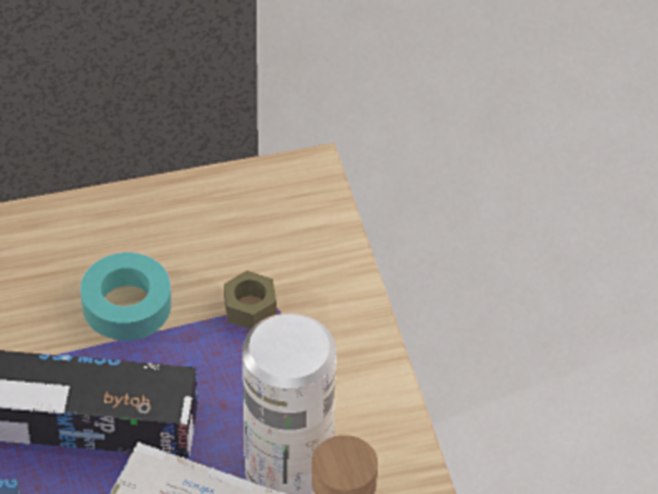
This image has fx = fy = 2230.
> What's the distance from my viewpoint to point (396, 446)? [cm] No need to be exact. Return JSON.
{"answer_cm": 138}
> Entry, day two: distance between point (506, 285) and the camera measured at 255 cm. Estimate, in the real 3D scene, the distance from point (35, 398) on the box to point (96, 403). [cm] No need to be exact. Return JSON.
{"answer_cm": 4}
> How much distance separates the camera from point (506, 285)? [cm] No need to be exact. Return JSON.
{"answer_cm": 255}
